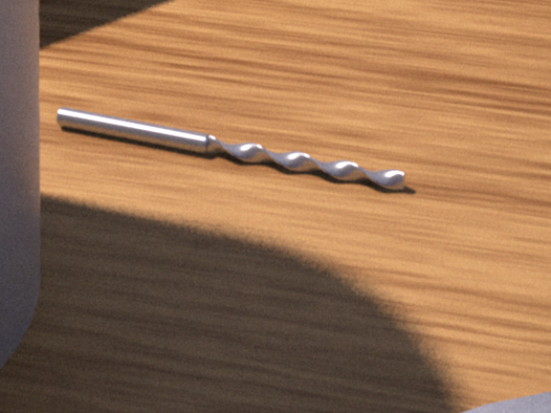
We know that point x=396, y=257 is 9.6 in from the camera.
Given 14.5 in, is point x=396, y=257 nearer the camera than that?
Yes

